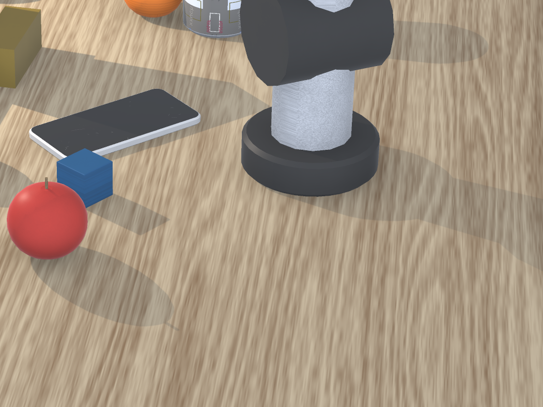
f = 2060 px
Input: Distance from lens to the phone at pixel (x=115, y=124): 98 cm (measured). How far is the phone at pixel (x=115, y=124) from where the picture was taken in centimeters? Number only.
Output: 98
